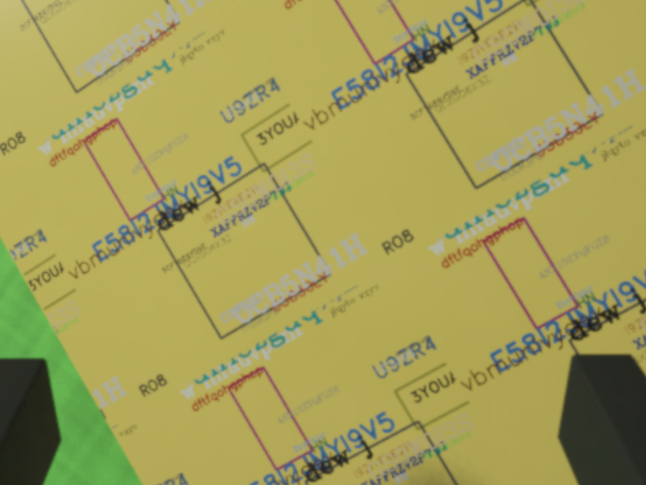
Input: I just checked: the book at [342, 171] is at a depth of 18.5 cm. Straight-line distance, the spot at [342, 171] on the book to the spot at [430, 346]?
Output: Approximately 4.7 cm.
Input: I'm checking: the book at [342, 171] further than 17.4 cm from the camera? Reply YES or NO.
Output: YES.
